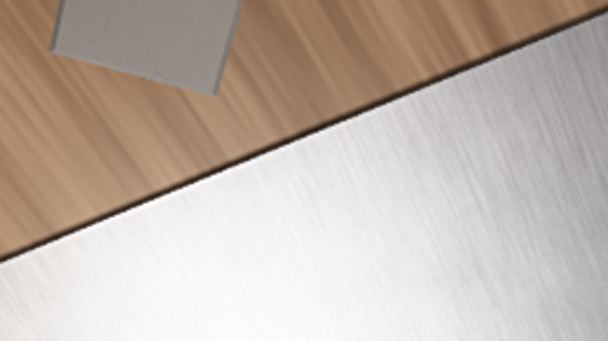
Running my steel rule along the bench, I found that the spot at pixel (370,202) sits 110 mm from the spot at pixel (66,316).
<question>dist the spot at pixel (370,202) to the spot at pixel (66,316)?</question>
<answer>110 mm.</answer>
